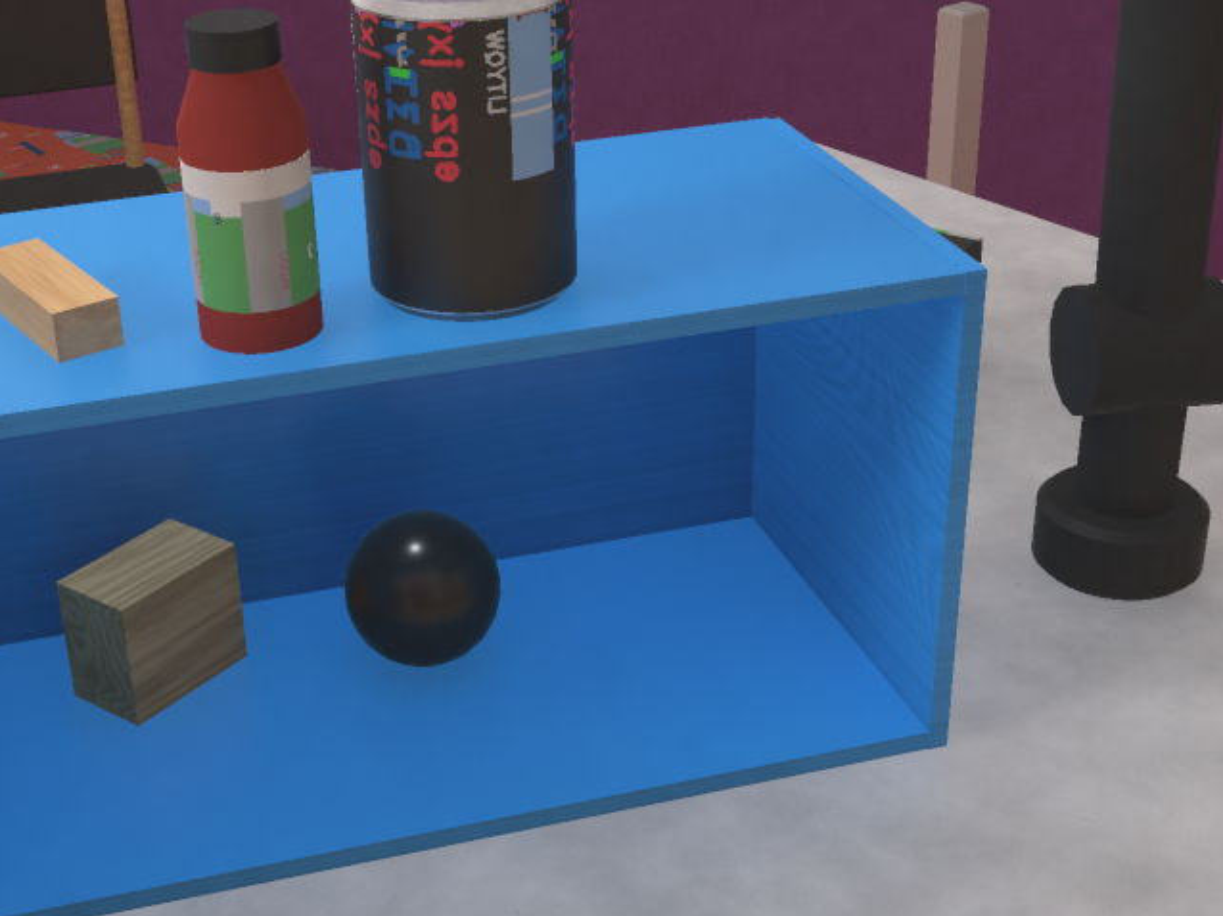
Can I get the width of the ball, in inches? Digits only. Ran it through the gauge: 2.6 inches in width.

2.6

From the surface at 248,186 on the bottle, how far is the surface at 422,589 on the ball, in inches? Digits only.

9.3

